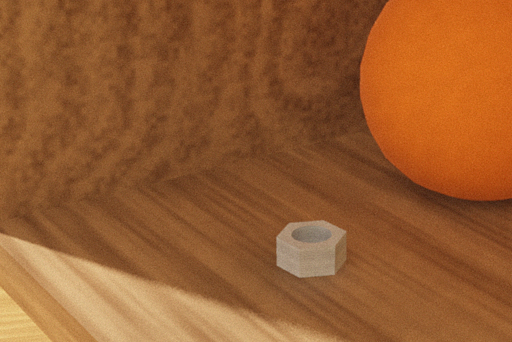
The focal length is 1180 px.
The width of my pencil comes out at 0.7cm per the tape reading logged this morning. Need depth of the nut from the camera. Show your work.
True span: about 1.8 cm
Endpoints: (276, 251), (345, 246)
Span in pixels = sqrt((345 - 276)^2 + (251 - 246)^2) = 69 px
Depth = focal length * true span / span in pixels = 1180 * 1.8 / 69 = 30.8 cm
